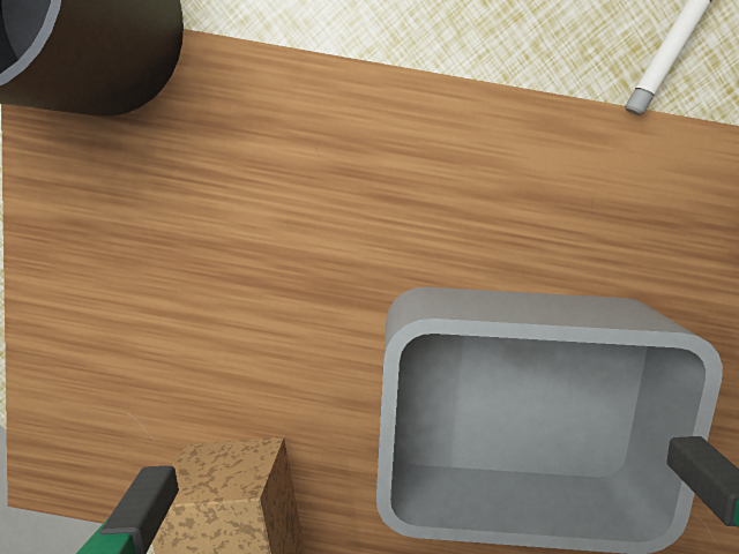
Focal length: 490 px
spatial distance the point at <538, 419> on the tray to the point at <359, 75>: 20 centimeters
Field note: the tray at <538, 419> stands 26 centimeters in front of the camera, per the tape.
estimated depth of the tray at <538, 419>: 26 centimeters
